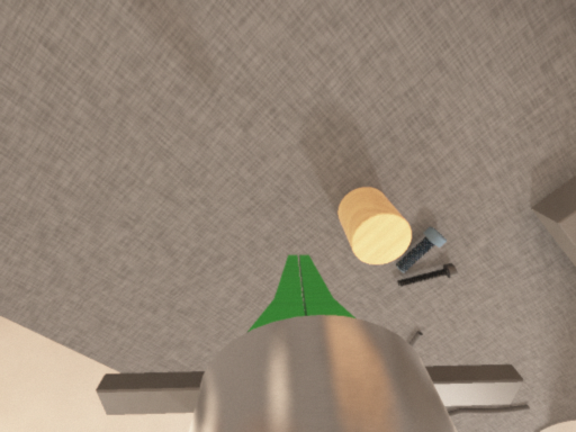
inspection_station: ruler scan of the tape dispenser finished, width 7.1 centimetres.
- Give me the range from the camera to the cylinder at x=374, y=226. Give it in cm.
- 17.2 centimetres.
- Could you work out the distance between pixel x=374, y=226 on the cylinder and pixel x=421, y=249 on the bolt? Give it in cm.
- 7.1 centimetres.
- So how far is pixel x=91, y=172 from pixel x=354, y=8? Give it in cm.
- 18.8 centimetres.
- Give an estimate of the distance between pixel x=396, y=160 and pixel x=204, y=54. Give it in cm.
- 13.6 centimetres.
